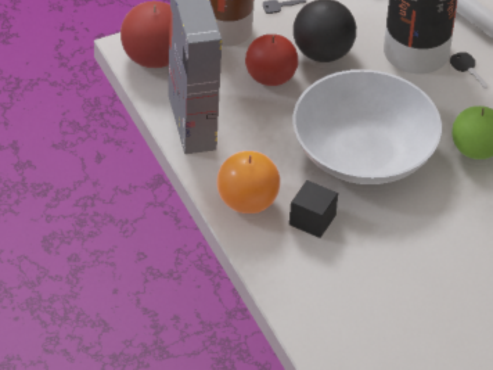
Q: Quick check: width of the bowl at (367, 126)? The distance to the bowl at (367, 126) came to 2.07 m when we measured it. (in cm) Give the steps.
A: Distance = 207.0 cm (given)
Opposite edges: (294, 126), (441, 126)
Size in the image = 441 − 294 = 147 px
Focal length ≈ 2380 px
Real size = distance × size in the image / focal length = 207.0 × 147 / 2380 = 12.8 cm
